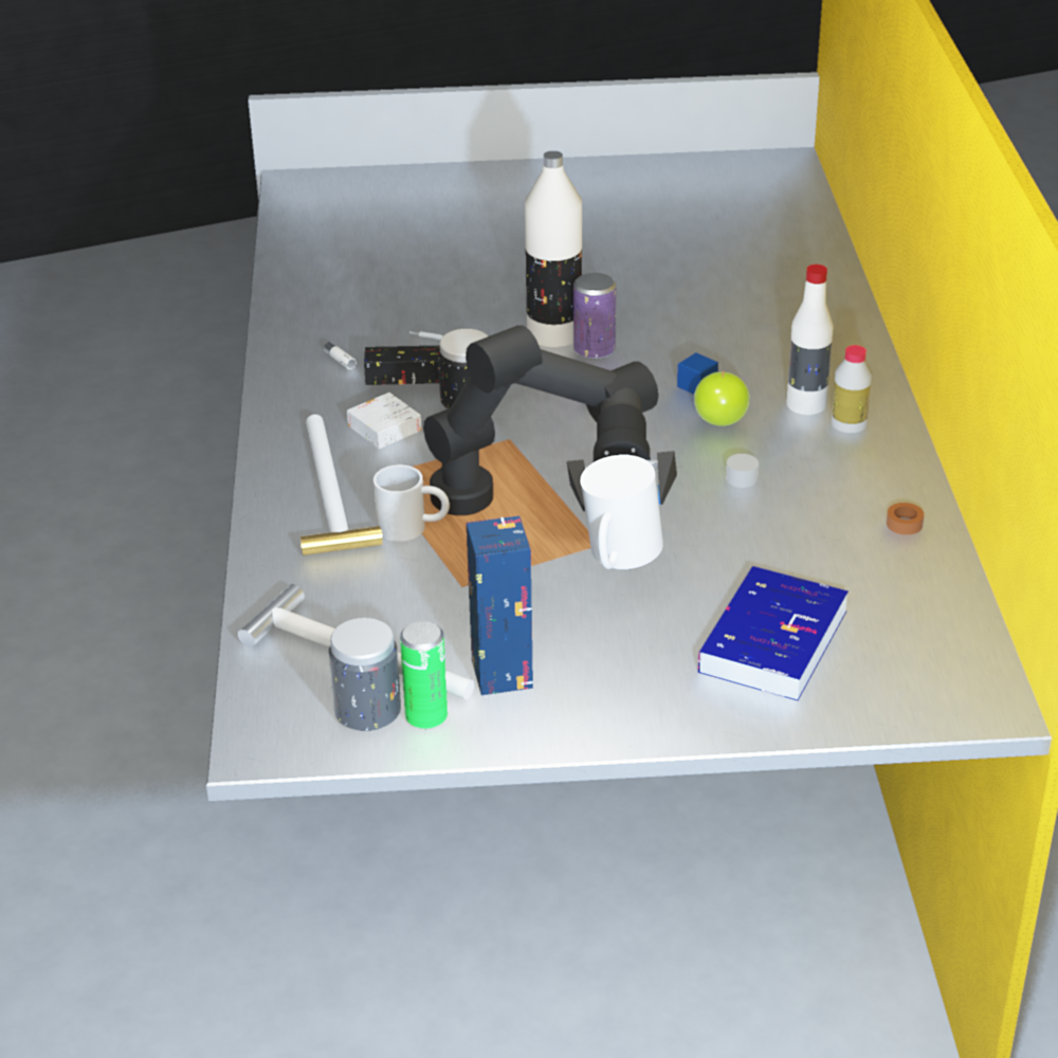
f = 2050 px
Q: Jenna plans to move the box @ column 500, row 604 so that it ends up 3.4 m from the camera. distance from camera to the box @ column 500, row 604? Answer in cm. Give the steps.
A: Physical span ≈ 7.5 cm
Edges: (470, 606), (531, 604)
Apparent span = √((531 − 470)² + (606 − 604)²) = 61 px
Depth = focal length × physical span ÷ apparent span = 2050 × 7.5 ÷ 61 = 252.0 cm
